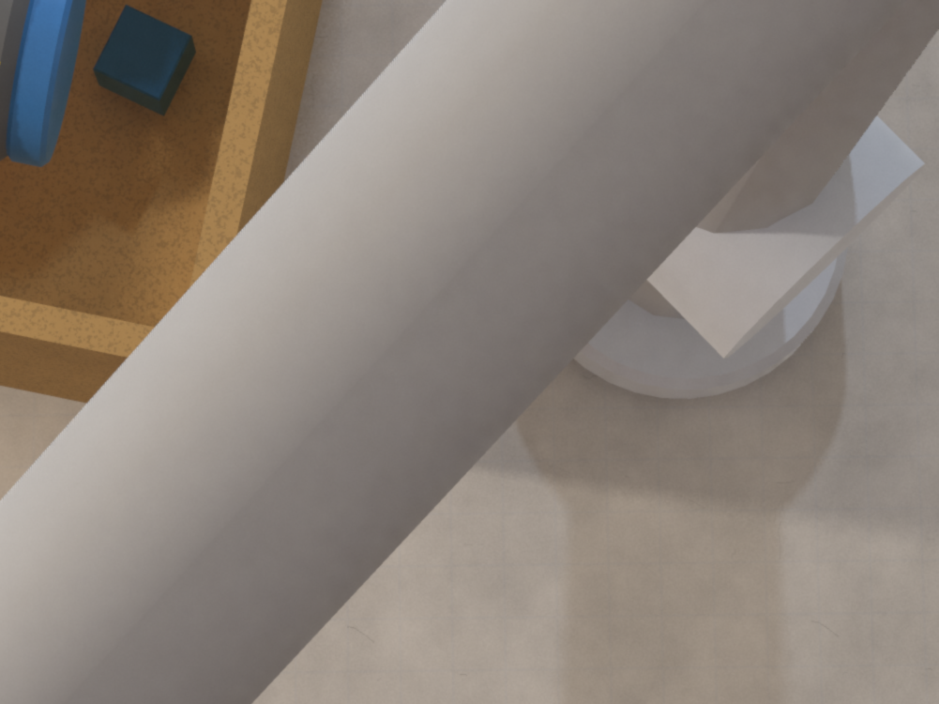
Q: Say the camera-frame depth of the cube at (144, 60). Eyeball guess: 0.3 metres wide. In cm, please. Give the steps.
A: Real size ≈ 3.4 cm
Opposite edges: (107, 41), (182, 79)
Apparent size = √((182 − 107)² + (79 − 41)²) = 84 px
Focal length ≈ 3320 px
Distance from the camera = focal length × real size / apparent size = 3320 × 3.4 / 84 = 134.4 cm
